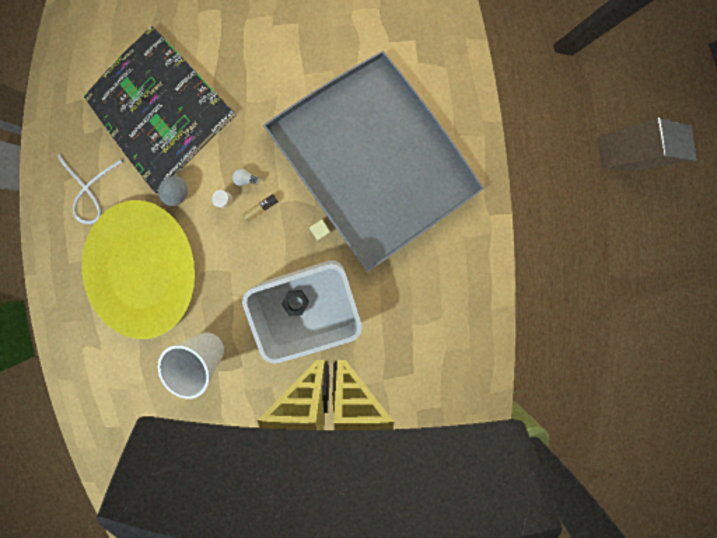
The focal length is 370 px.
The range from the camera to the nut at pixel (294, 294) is 483 mm.
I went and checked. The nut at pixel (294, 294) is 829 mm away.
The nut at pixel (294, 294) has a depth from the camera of 829 mm.
